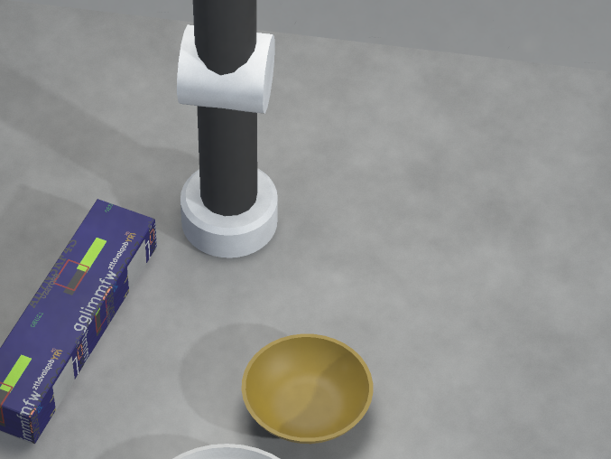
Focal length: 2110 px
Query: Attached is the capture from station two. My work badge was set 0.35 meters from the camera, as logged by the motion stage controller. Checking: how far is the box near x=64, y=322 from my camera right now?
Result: approximately 1.53 meters
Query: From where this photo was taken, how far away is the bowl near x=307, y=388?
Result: approximately 1.54 meters
